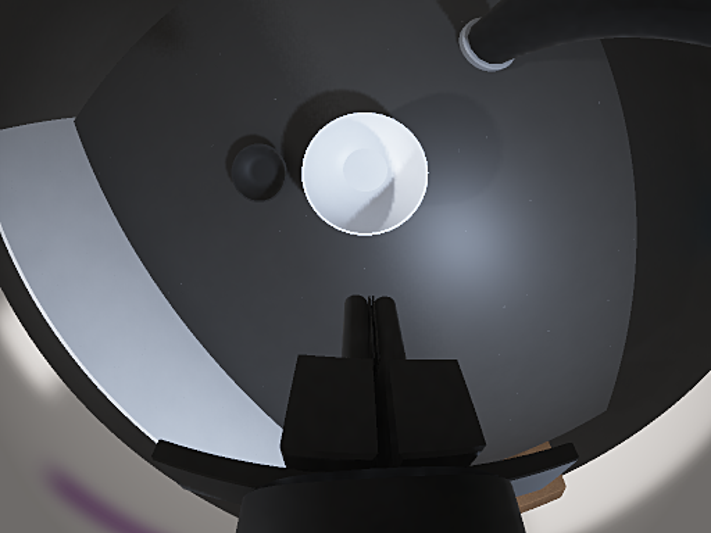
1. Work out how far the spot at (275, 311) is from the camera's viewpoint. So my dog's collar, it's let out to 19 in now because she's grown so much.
21.6 in
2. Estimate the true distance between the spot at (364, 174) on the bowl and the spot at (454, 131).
6.2 in
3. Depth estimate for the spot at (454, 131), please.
15.4 in
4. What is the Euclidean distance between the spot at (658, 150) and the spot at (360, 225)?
72.3 in
